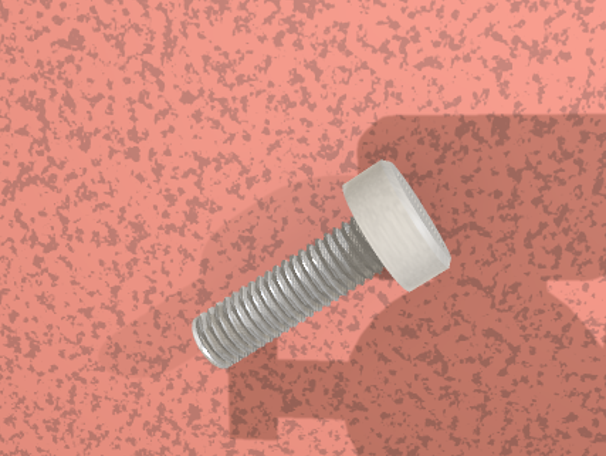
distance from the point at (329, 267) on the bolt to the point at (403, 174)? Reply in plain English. Around 4.3 cm.
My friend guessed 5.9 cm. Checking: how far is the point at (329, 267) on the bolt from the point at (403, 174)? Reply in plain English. Around 4.3 cm, point to point.
